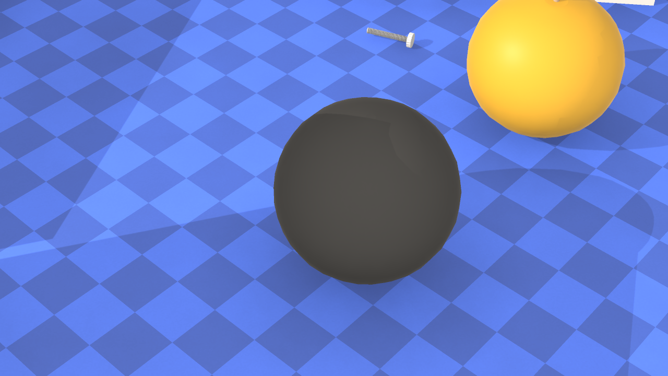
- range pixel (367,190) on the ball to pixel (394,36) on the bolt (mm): 175
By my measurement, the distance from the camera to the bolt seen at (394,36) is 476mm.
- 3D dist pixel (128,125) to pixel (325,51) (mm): 103
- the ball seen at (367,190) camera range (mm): 319
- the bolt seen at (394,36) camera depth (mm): 476
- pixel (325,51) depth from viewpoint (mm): 473
